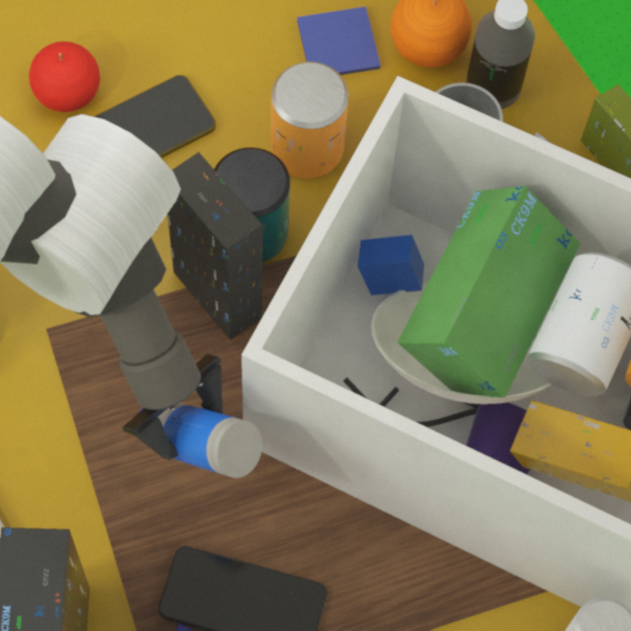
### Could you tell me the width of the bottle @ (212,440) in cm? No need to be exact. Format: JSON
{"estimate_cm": 5}

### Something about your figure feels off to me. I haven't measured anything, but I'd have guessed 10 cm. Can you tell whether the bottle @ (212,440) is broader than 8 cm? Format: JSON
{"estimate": false}

